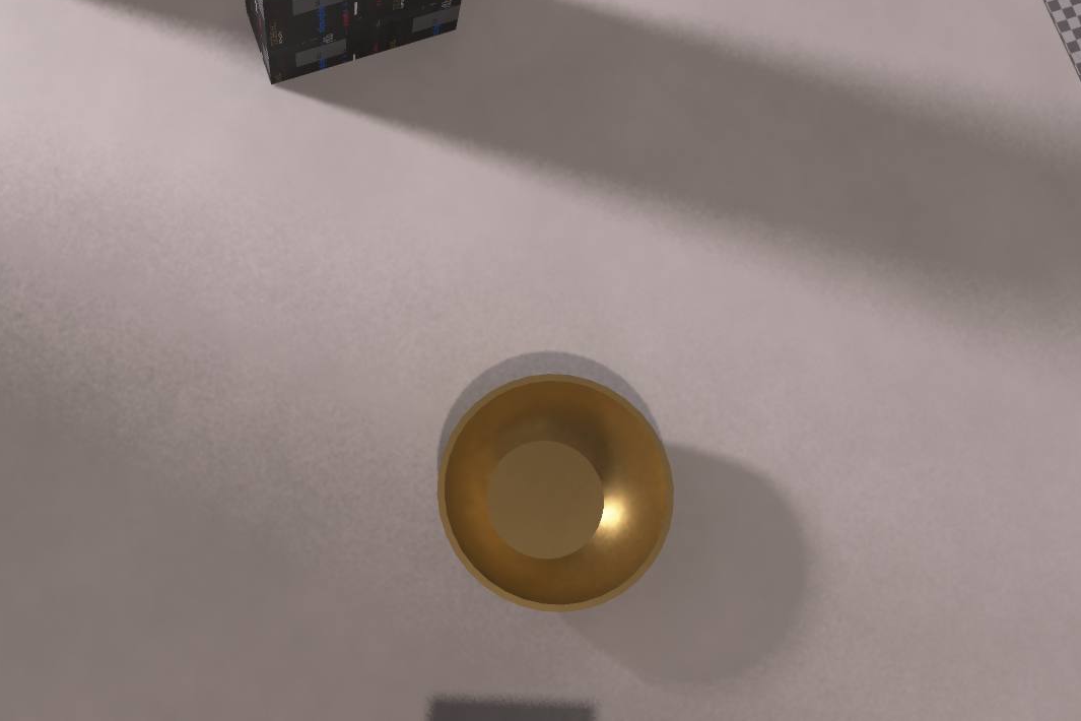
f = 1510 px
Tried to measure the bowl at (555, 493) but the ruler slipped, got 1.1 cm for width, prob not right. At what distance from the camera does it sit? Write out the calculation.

Real size ≈ 9.8 cm
Opposite edges: (437, 493), (673, 493)
Apparent size = 673 - 437 = 236 px
Depth = focal length · real size / apparent size = 1510 · 9.8 / 236 = 62.7 cm
